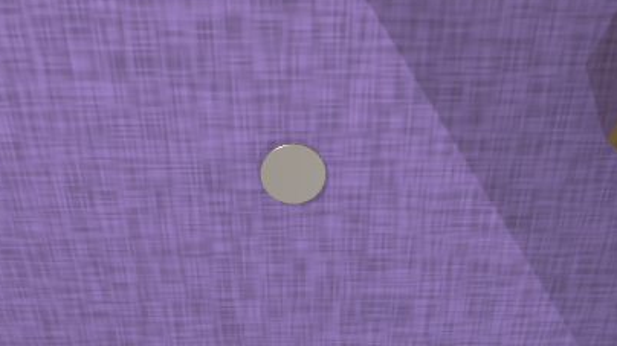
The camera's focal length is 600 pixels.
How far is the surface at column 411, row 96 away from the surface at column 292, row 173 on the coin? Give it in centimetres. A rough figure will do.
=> approximately 5 cm
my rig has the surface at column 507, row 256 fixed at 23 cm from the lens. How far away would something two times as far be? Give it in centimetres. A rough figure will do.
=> 46 cm
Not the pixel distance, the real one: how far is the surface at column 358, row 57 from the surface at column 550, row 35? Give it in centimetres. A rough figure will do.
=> approximately 6 cm
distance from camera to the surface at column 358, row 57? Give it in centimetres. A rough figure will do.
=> approximately 20 cm
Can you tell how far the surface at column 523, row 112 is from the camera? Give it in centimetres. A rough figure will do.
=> approximately 21 cm
